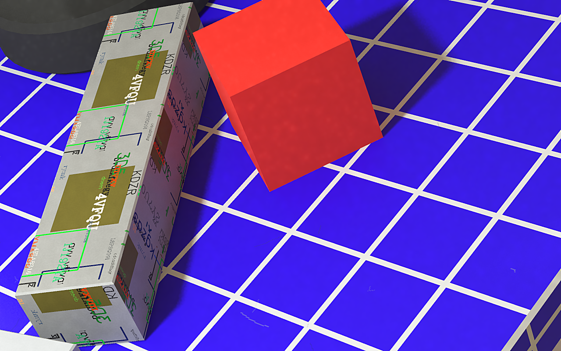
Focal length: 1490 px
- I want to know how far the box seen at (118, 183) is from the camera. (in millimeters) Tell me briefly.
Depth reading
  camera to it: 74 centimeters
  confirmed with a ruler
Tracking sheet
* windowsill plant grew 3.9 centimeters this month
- It's 740 mm.
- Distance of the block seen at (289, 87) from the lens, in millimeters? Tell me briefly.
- 733 mm.
